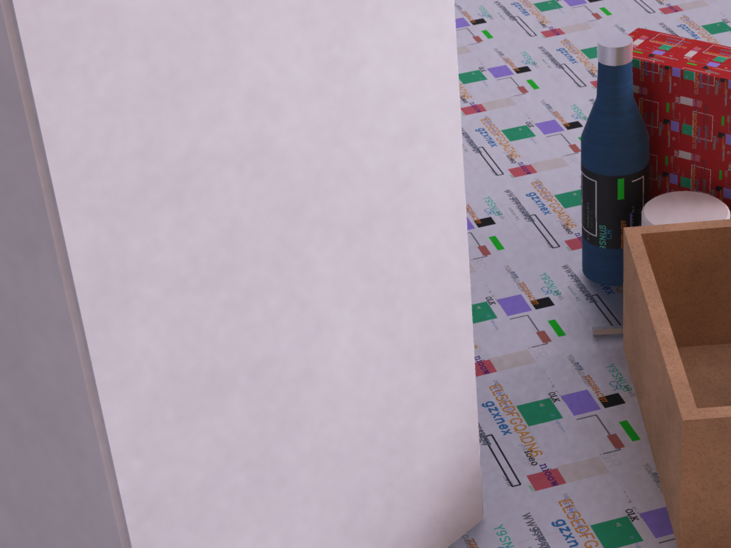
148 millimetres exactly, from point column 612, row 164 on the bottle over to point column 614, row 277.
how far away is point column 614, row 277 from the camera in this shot About 1790 millimetres.
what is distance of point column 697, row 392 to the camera About 1608 millimetres.
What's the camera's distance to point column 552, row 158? About 2068 millimetres.
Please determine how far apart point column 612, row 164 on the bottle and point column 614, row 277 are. 148 millimetres.
